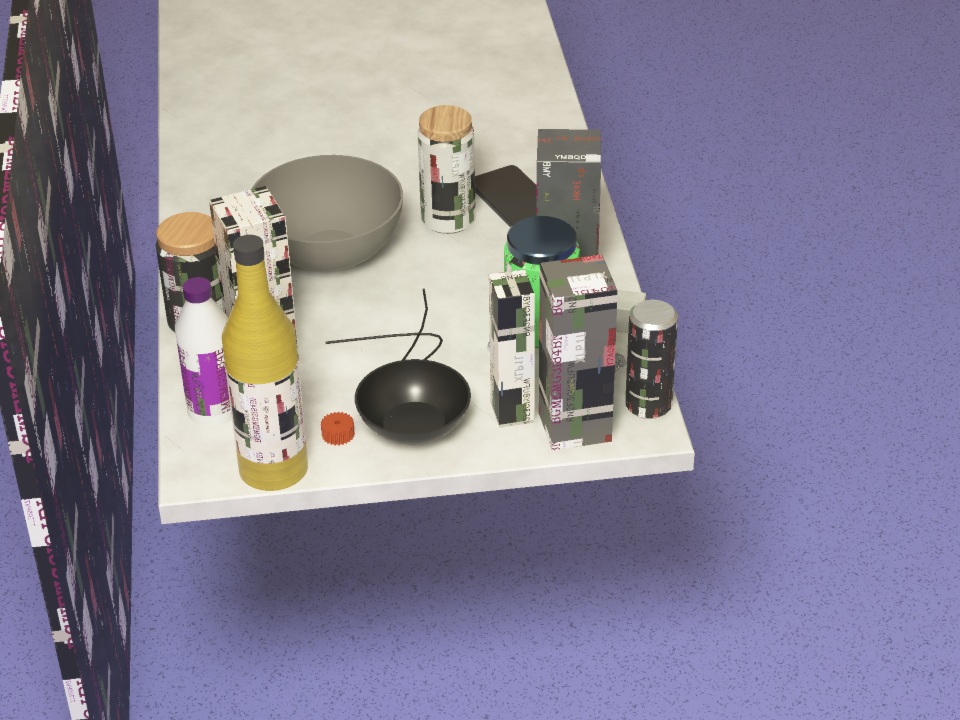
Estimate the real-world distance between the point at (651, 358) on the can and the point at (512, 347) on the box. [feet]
0.5
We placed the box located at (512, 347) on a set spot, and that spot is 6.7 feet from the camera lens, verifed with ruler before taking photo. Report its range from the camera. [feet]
6.7
